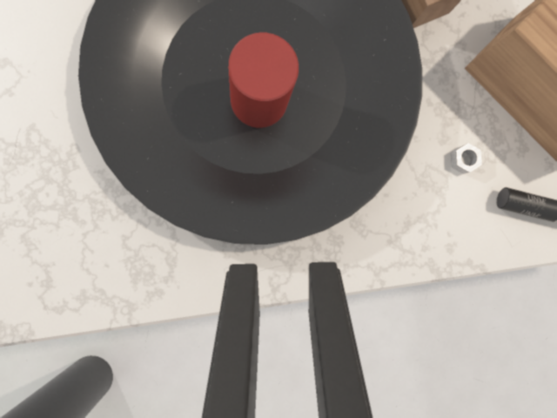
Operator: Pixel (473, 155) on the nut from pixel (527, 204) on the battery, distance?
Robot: 0.044 m
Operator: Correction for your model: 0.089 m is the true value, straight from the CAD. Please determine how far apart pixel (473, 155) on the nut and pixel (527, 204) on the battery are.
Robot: 0.089 m
